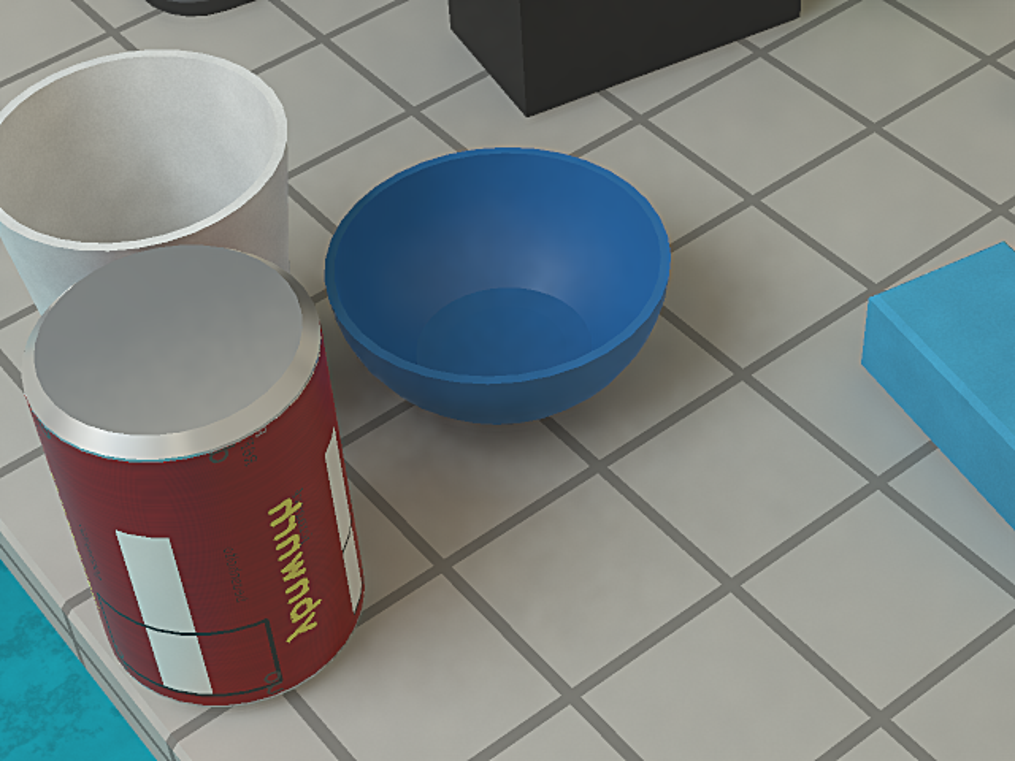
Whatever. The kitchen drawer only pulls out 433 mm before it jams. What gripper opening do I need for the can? 72 mm
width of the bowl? 102 mm
